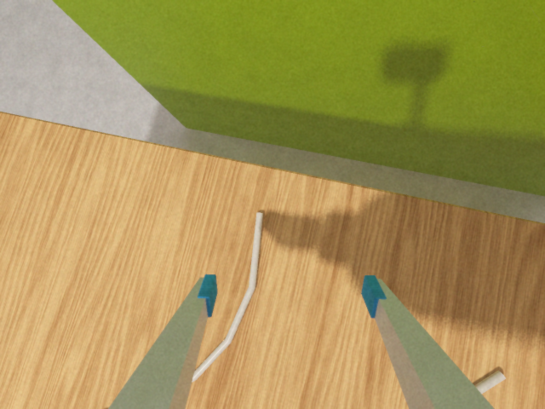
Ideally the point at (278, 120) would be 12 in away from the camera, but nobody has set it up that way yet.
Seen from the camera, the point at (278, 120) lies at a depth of 30 in.
